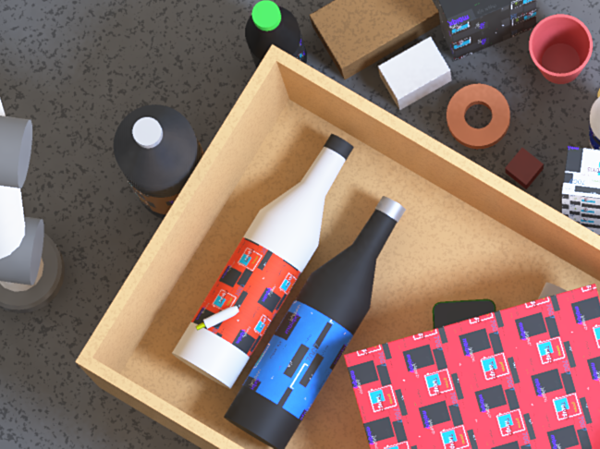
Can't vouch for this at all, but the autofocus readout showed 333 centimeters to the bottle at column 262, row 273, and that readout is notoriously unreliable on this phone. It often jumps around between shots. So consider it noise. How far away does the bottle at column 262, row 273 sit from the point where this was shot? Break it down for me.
Physical size: about 30.5 cm
Endpoints: (200, 372), (343, 139)
Size in the image = sqrt((343 - 200)^2 + (372 - 139)^2) = 273 px
Focal length: about 3950 px
Distance = focal length * physical size / size in the image = 3950 * 30.5 / 273 = 441.3 cm
